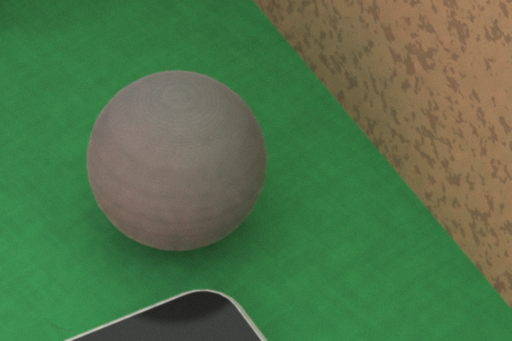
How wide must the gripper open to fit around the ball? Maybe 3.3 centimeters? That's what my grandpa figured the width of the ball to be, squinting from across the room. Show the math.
Distance from the camera ≈ 47.9 cm
Endpoints: (95, 122), (257, 198)
Size in the image = √((257 - 95)² + (198 - 122)²) = 179 px
Focal length ≈ 2040 px
Physical size = distance from the camera · size in the image / focal length = 47.9 · 179 / 2040 = 4.2 cm
